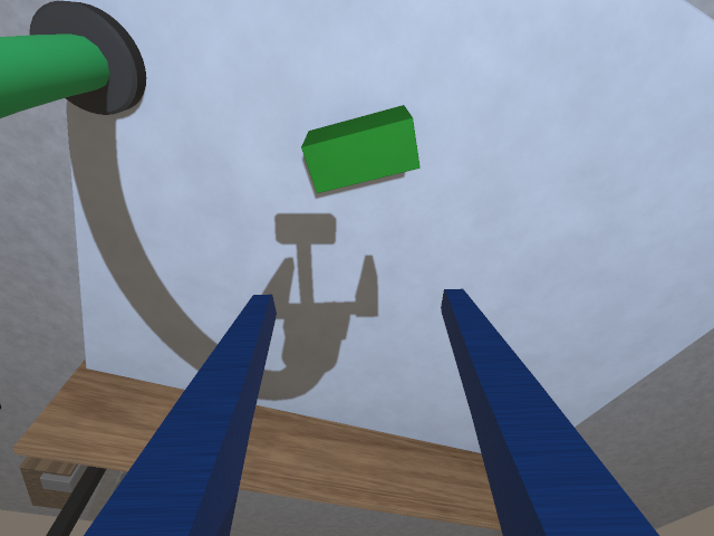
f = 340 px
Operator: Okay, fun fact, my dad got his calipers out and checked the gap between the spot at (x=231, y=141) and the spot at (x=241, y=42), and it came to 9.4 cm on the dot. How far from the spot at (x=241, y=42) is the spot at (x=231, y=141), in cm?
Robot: 9.4
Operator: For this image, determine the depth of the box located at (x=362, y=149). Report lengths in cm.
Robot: 31.2
